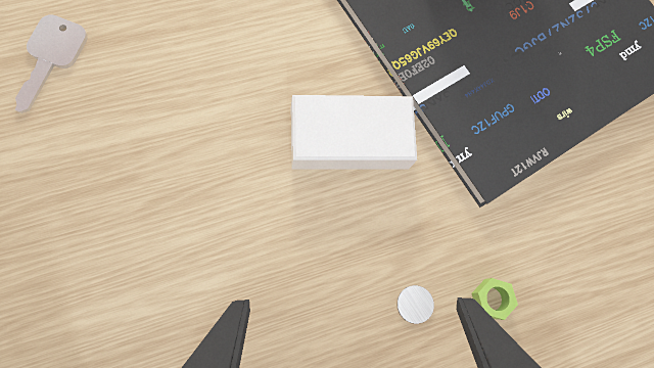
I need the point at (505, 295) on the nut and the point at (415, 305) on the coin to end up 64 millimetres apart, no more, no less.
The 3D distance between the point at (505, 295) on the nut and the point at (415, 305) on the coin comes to 49 millimetres.
